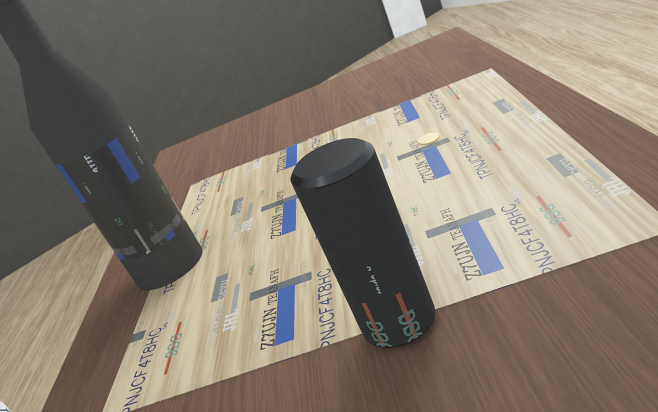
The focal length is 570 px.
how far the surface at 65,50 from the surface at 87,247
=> The distance is about 86.8 centimetres.
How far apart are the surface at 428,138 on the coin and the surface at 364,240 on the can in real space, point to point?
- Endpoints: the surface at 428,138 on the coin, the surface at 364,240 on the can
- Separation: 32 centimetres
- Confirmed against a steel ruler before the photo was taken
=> I get 32 centimetres.
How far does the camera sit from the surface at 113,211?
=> Depth: 53.2 centimetres.
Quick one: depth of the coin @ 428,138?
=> It's 62.7 centimetres away.
